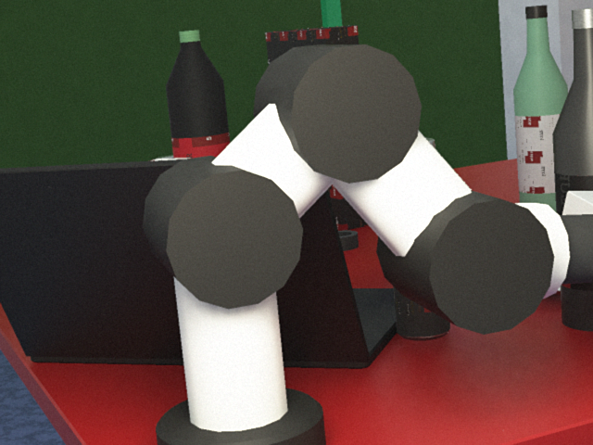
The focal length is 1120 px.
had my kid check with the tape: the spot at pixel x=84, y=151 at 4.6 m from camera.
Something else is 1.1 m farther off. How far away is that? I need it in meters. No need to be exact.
5.7
